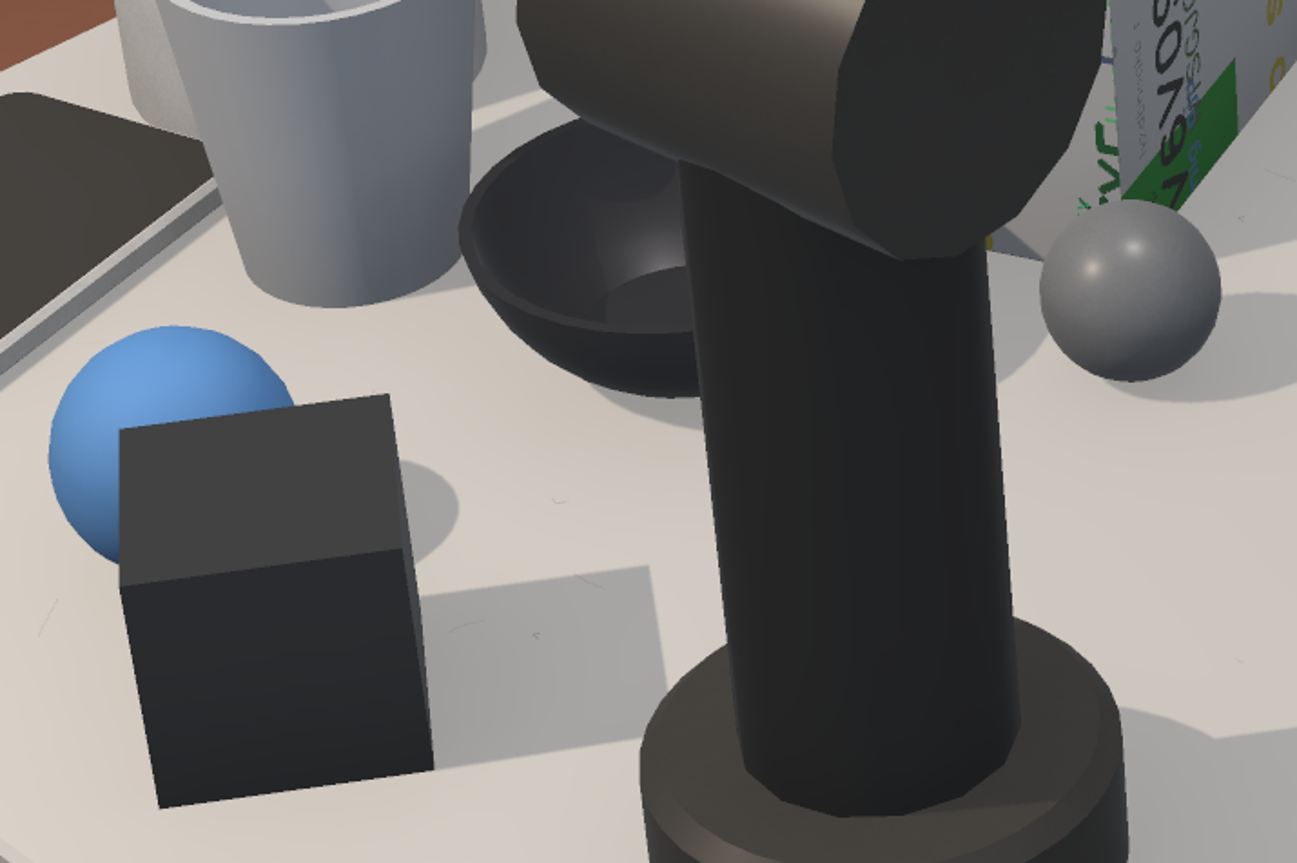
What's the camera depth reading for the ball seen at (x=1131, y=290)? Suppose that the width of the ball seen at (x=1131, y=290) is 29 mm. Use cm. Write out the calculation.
True size ≈ 2.9 cm (given)
Edges: (1040, 290), (1219, 290)
Apparent size = 1219 − 1040 = 179 px
Focal length ≈ 5240 px
Depth = focal length × true size ÷ apparent size = 5240 × 2.9 ÷ 179 = 84.9 cm
